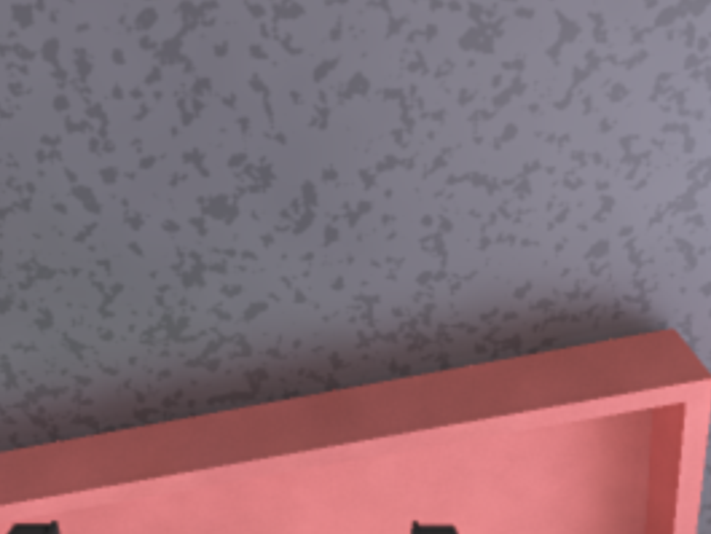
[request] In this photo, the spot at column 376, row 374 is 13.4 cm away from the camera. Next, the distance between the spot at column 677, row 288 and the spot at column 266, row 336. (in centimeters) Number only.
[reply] 7.7
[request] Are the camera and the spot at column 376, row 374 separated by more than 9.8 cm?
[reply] yes
